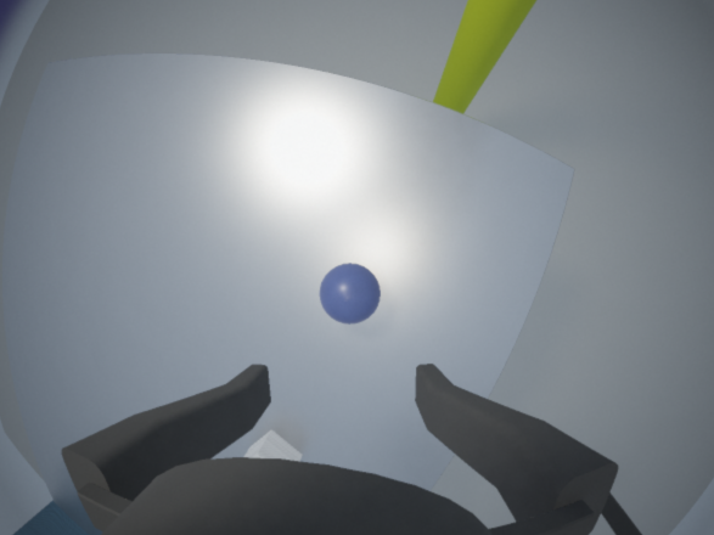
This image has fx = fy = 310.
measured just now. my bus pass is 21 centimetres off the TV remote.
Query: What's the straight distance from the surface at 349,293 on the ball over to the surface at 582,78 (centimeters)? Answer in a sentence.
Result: I'd say 163.7 cm.
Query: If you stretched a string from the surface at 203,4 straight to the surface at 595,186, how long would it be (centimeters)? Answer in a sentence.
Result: I'd say 225.8 cm.
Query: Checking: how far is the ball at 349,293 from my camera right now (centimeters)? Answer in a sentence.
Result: It's roughly 25.7 cm from the lens.
